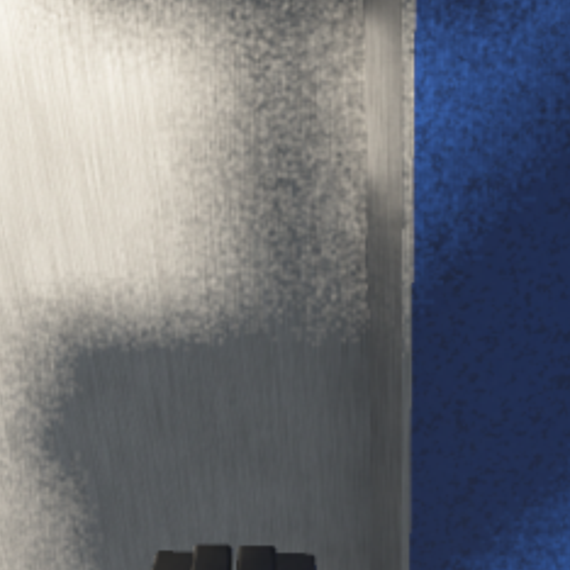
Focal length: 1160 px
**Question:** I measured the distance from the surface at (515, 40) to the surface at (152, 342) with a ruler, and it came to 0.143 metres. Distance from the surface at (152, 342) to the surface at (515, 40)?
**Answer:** 0.143 metres

